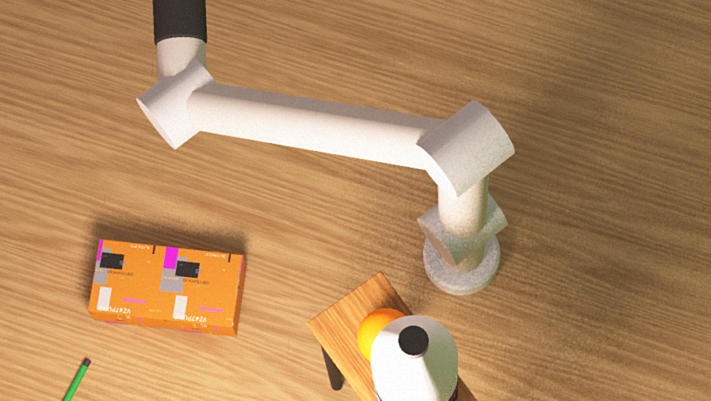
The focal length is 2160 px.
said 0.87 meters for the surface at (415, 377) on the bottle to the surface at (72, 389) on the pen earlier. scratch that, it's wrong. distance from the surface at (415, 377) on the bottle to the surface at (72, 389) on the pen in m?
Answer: 0.71
